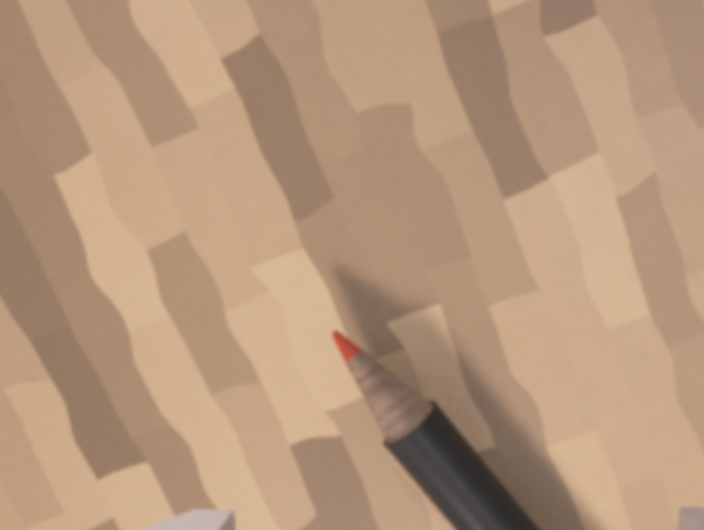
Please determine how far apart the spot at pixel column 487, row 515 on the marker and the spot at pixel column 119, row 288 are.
0.107 meters.

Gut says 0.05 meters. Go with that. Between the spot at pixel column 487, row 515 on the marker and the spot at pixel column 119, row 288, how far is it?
0.107 meters.

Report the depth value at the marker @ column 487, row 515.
0.204 meters.

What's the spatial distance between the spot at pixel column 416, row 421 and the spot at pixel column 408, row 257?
0.04 meters.

